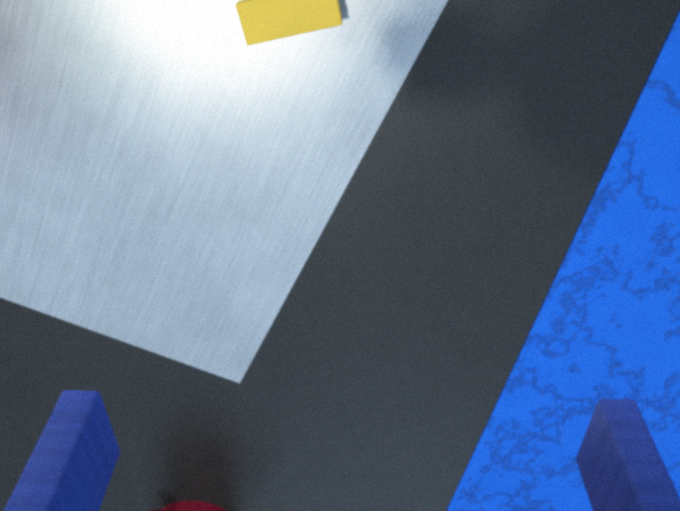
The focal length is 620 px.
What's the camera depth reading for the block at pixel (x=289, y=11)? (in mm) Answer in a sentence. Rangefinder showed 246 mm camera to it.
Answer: The distance from the camera to the block at pixel (x=289, y=11) is 246 mm.
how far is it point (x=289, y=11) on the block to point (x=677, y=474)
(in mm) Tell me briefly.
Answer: Straight-line distance, point (x=289, y=11) on the block to point (x=677, y=474): 1271 mm.
